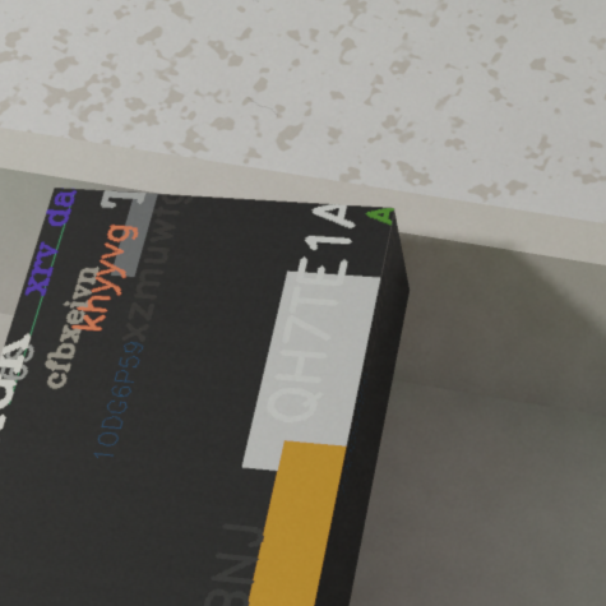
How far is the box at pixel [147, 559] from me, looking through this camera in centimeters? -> Approximately 48 cm
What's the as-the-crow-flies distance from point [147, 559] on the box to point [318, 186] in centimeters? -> Approximately 13.4 cm
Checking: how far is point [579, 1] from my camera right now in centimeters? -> Approximately 71.6 cm
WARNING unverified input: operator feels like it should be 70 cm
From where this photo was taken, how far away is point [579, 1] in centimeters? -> Approximately 71.6 cm
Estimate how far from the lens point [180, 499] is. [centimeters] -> Approximately 48.8 cm
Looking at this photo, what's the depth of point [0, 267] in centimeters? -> Approximately 61.1 cm
